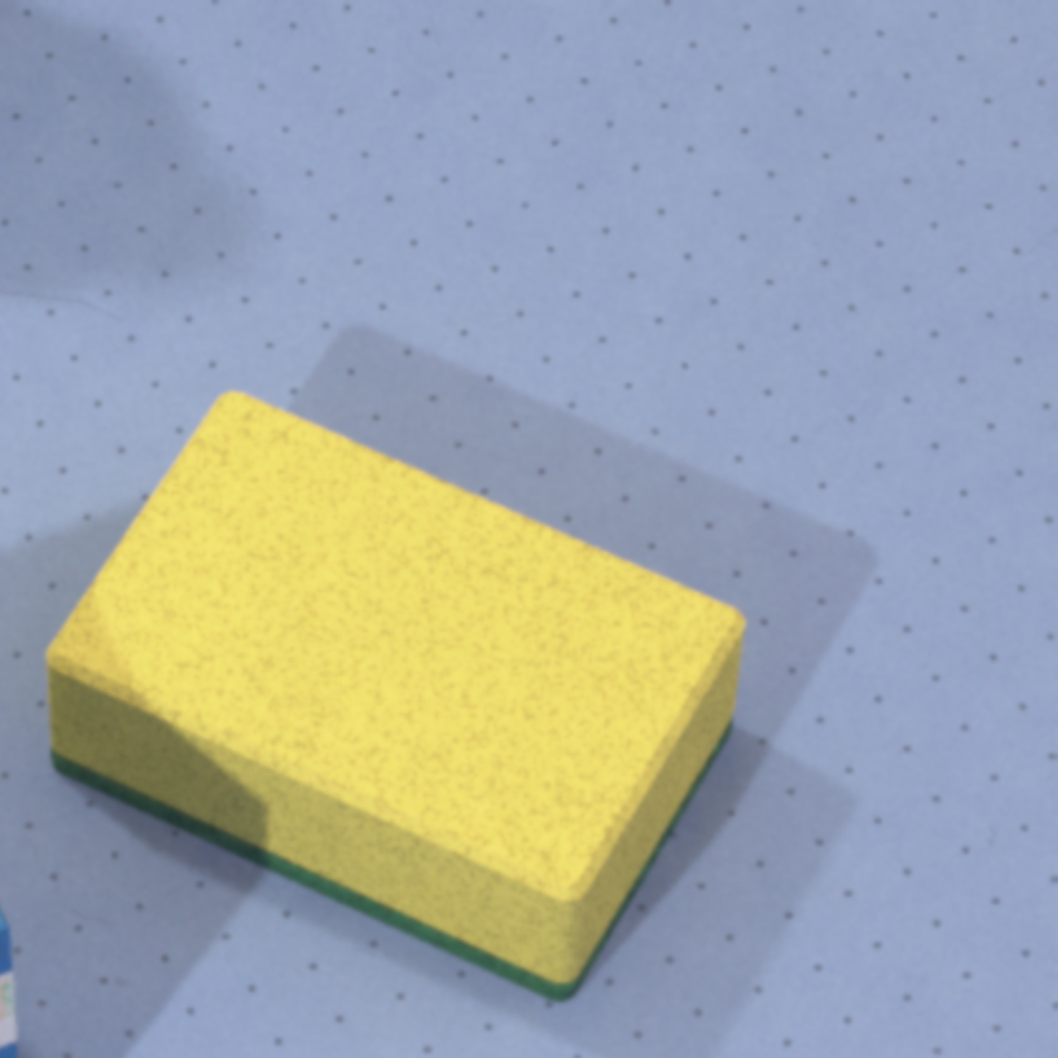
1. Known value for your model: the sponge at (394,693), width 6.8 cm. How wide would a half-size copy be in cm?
3.4 cm
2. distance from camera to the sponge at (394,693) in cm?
96 cm
